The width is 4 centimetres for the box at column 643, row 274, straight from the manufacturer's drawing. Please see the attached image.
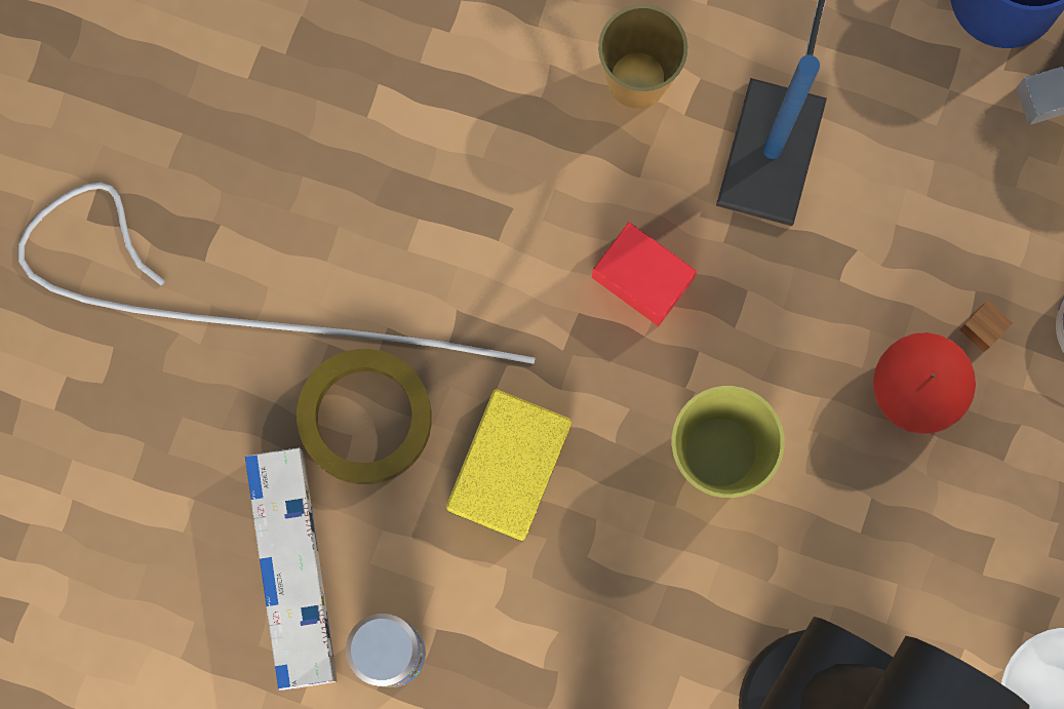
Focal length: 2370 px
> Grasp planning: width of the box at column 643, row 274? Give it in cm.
4
